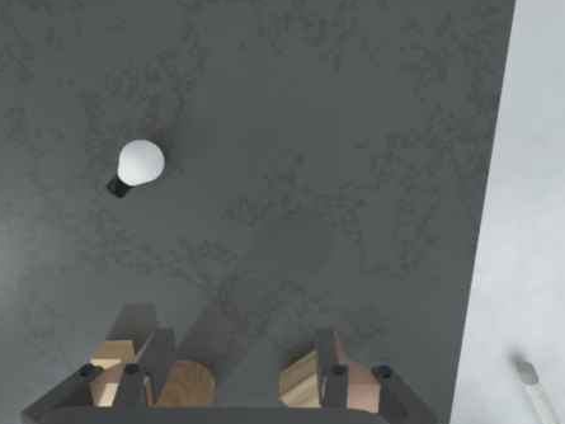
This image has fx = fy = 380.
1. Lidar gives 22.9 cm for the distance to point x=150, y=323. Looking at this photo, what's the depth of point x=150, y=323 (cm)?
22.9 cm
